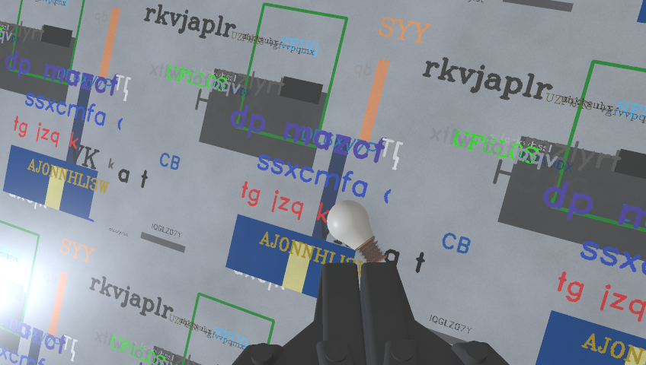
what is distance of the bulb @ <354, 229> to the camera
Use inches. roughly 11.3 inches
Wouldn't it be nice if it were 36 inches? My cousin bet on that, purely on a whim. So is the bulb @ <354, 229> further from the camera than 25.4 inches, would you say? no
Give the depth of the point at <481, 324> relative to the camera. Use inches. roughly 11.4 inches
